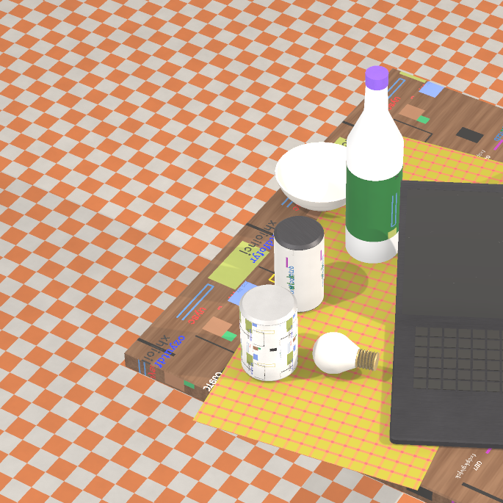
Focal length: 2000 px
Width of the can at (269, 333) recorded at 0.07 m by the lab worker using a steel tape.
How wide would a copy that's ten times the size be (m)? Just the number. 0.7
